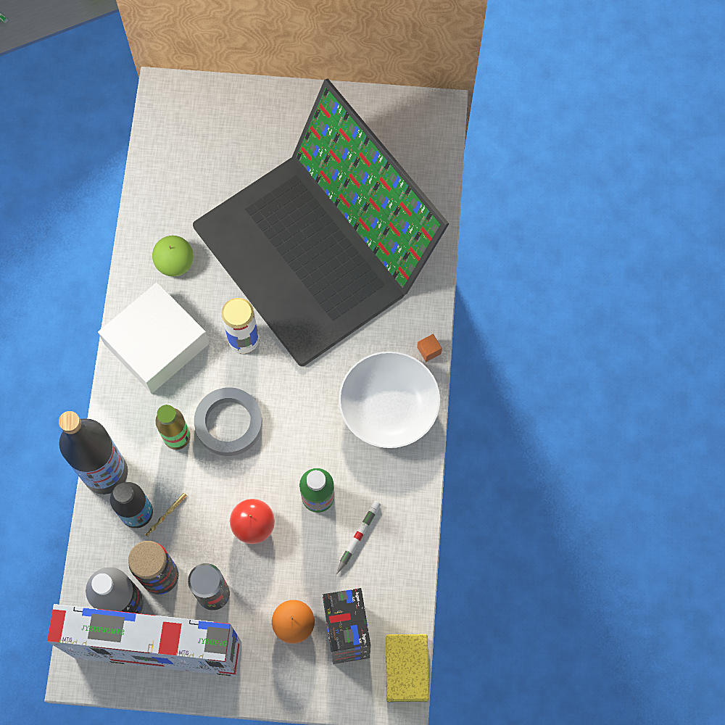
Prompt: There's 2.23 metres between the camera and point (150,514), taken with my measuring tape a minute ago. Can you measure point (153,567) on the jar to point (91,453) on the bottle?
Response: 0.2 metres

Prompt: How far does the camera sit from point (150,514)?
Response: 2.23 metres

